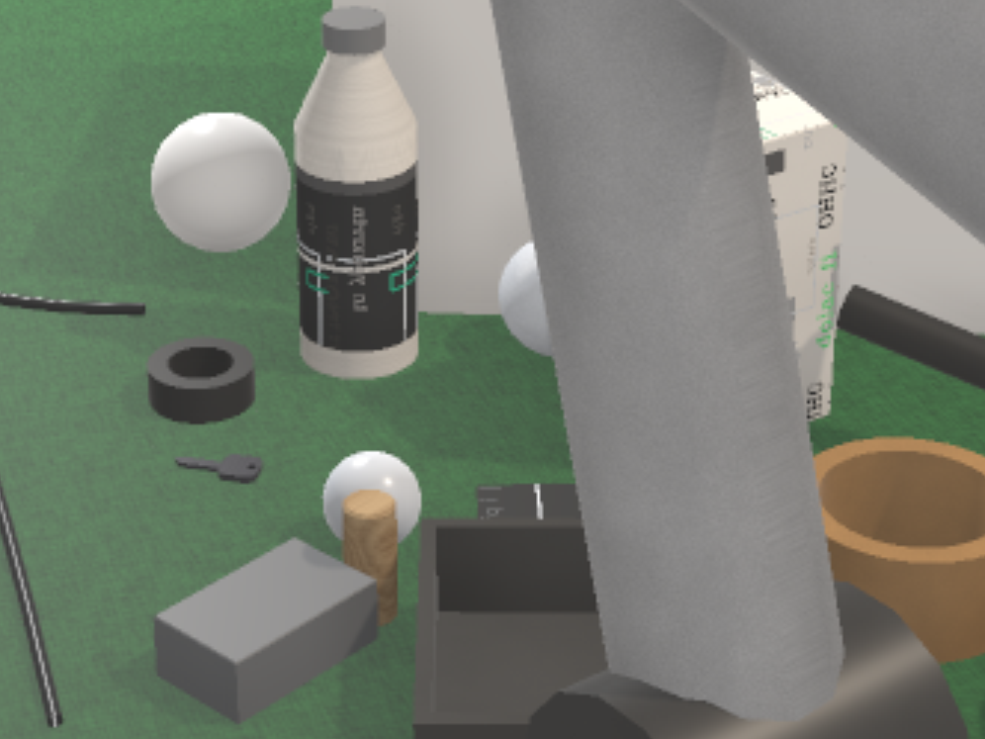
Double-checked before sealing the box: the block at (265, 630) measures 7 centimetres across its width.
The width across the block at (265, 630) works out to 7 centimetres.
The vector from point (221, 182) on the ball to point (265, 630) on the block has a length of 47 centimetres.
